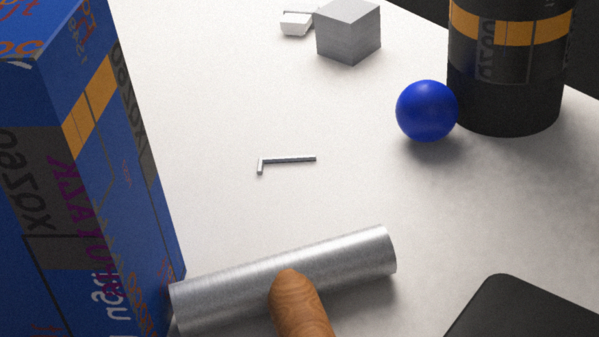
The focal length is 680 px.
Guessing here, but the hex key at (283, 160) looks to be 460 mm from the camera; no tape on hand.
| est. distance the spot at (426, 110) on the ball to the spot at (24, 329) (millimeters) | 248 |
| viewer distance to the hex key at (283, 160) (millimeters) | 433 |
